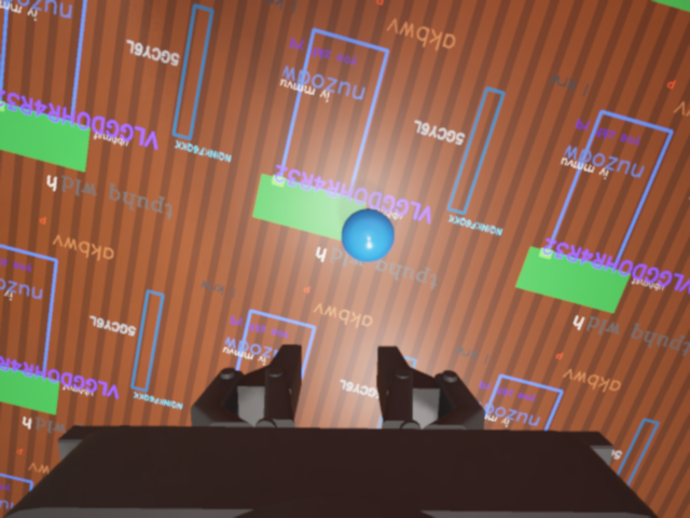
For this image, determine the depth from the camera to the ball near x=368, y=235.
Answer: 25.5 cm.
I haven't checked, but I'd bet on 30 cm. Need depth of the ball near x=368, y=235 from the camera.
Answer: 25.5 cm.
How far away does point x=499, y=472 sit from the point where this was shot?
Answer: 6.4 cm.
